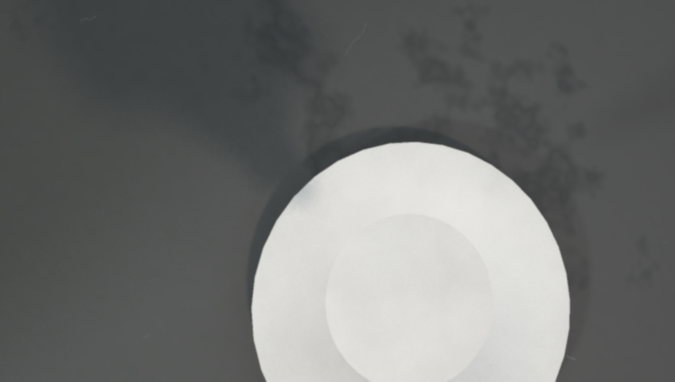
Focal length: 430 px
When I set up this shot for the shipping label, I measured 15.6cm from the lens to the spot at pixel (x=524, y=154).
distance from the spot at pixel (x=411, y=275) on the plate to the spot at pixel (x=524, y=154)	6.1cm.
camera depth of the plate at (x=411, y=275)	14.2cm.
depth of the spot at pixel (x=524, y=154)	15.6cm.
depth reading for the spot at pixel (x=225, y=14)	14.5cm.
